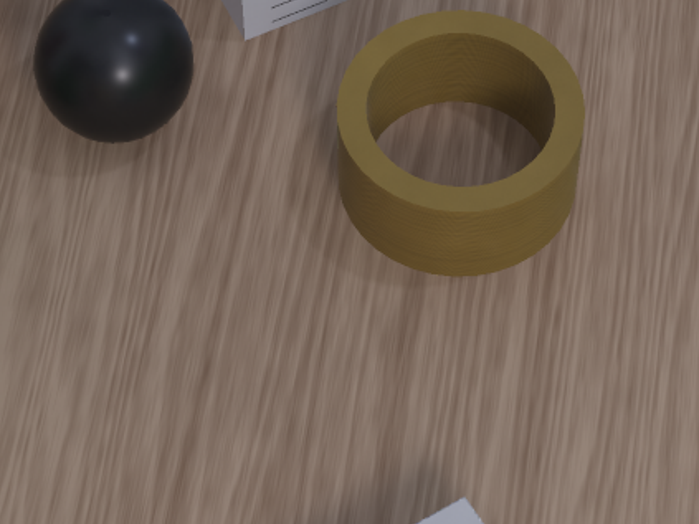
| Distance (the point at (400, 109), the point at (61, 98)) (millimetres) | 145 |
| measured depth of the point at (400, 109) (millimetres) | 1046 |
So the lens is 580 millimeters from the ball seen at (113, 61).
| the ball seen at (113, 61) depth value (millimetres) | 580 |
